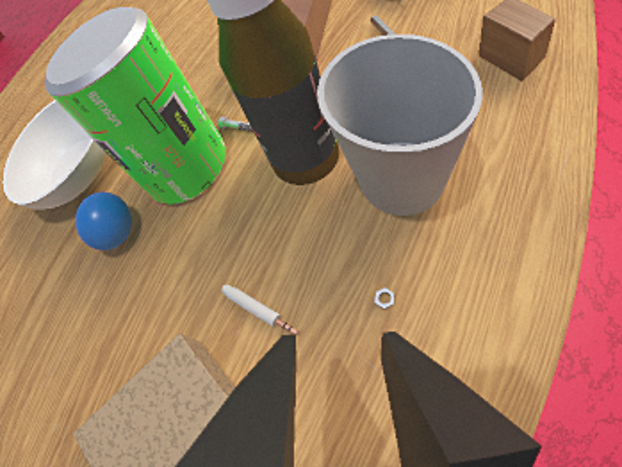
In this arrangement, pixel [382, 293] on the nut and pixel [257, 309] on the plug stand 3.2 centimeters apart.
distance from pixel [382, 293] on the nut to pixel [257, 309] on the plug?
3.2 centimeters

